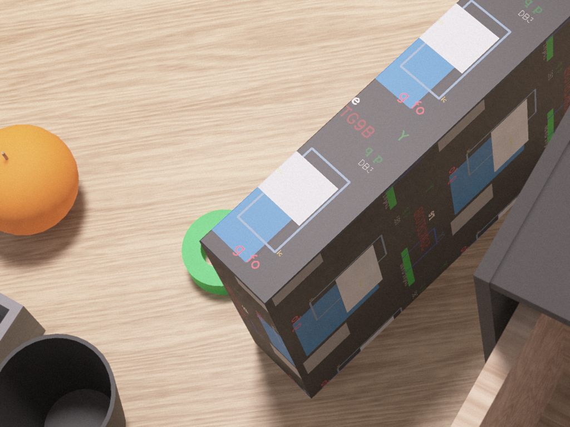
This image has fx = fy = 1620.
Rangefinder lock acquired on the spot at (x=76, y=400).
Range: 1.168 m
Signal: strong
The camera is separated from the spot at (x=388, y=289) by 1.105 m.
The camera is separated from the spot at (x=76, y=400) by 1.168 m.
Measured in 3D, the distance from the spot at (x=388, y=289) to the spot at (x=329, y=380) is 0.087 m.
